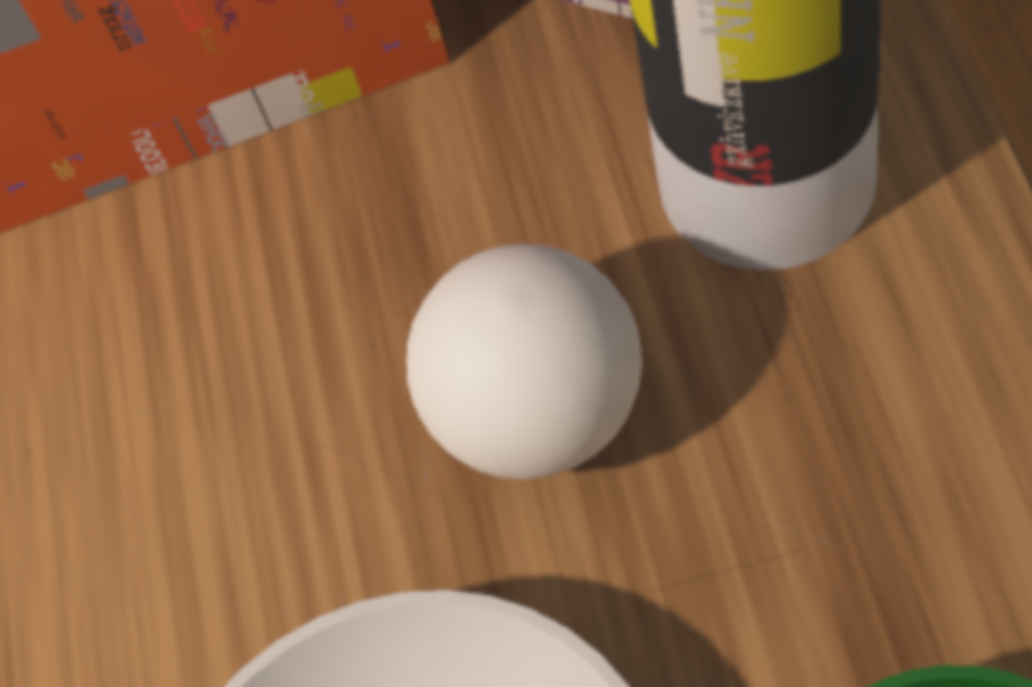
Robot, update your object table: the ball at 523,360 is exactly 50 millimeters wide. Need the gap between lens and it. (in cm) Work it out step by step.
Actual span ≈ 5.0 cm (your figure)
Edges: (408, 361), (640, 361)
Span in pixels = 640 - 408 = 232 px
Focal length ≈ 1780 px
Distance from the camera = focal length · actual span / span in pixels = 1780 · 5.0 / 232 = 38.4 cm
